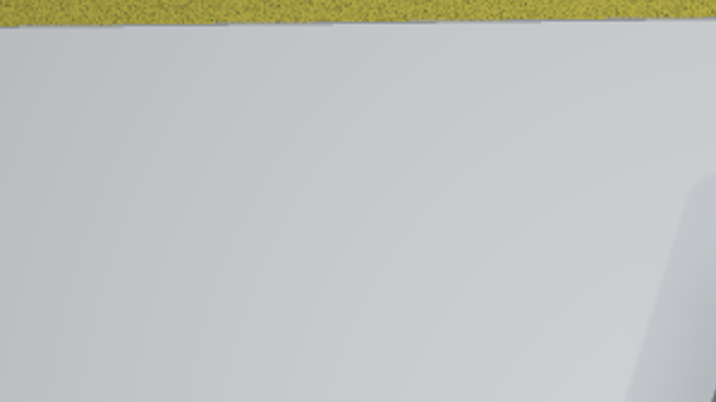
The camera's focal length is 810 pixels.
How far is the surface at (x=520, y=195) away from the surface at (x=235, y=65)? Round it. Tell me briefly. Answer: They're about 0.17m apart.
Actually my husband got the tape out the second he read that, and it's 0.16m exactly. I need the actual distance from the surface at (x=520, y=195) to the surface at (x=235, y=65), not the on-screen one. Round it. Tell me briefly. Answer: 0.16m, going by the figure you gave.
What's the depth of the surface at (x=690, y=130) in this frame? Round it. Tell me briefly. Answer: That's 0.39m.
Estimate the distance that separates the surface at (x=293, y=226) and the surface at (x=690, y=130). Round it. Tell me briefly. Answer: Straight line: 0.19m.
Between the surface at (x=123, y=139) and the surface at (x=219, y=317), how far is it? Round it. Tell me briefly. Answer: It comes to 0.11m.
